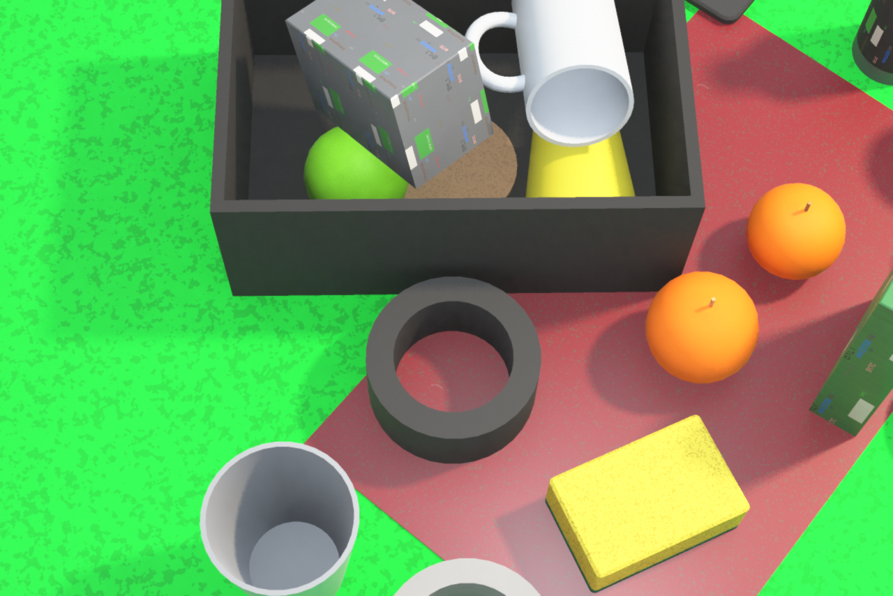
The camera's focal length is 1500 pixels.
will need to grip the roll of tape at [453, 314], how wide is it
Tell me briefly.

Around 11 cm, I'd say.

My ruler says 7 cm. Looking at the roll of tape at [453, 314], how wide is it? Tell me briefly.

It's 7 cm.

